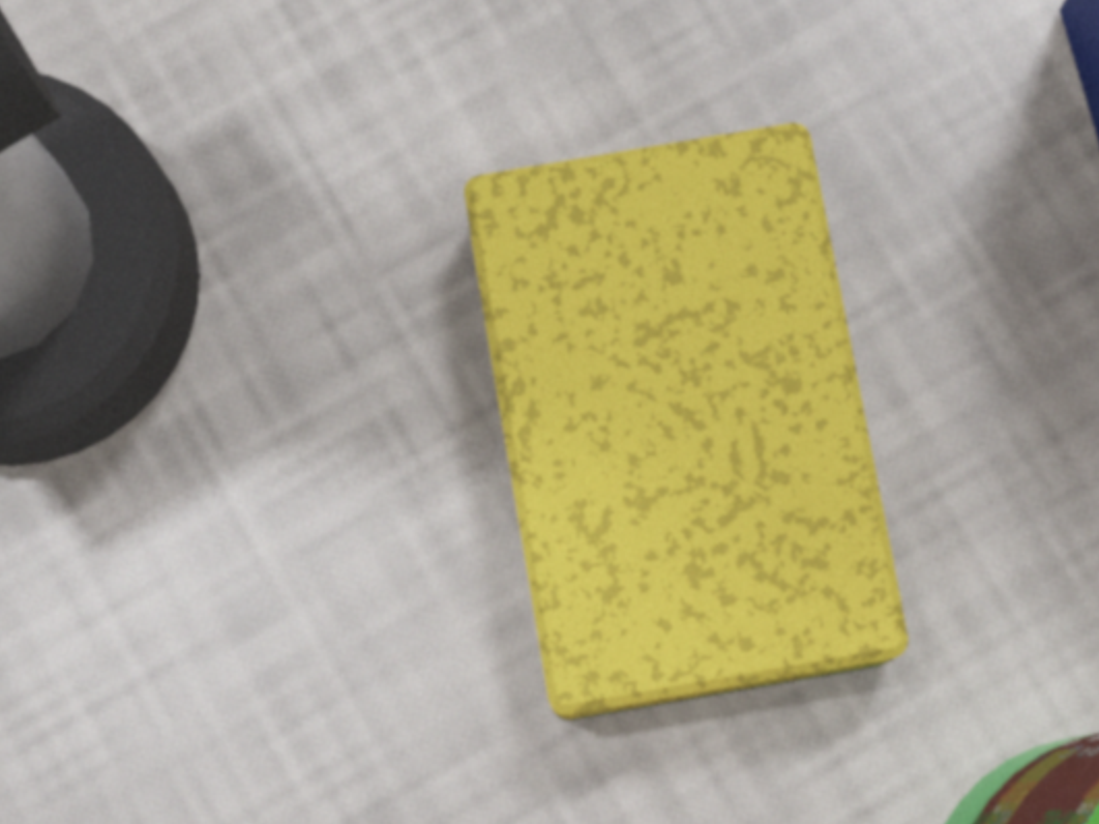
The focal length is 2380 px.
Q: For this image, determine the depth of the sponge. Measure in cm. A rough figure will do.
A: 49 cm
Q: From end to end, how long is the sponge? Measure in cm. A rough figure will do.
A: 11 cm
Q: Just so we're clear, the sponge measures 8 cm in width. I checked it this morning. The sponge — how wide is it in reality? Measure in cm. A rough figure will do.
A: 8 cm
